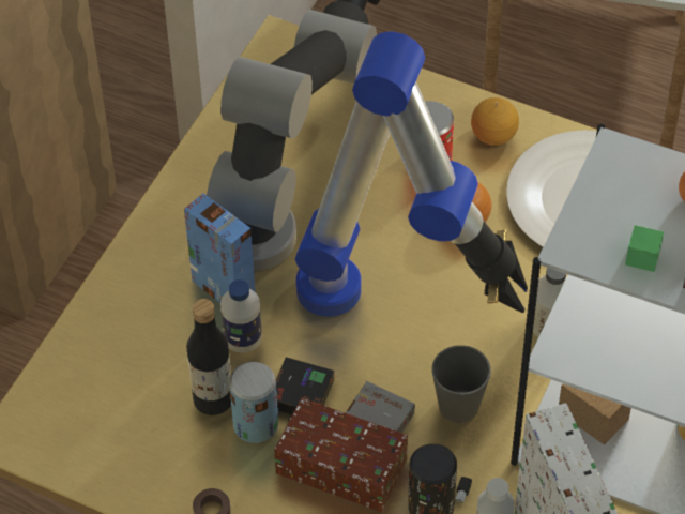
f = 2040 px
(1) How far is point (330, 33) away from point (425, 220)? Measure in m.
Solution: 0.58
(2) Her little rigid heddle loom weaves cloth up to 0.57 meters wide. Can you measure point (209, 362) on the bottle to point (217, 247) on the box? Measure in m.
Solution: 0.2
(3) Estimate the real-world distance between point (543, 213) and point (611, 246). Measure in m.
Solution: 0.65
